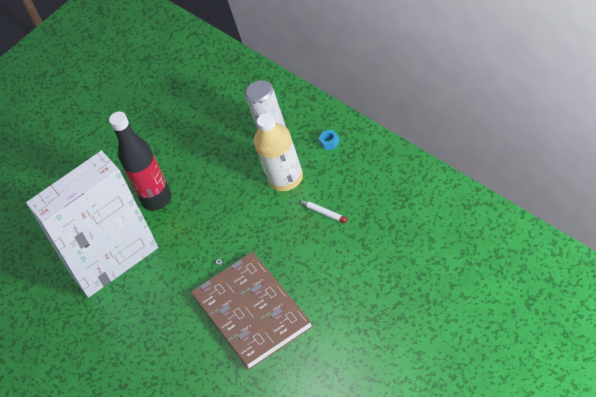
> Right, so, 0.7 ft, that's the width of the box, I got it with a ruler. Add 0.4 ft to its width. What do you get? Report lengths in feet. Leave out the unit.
1.1
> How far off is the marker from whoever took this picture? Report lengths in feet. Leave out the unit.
10.1
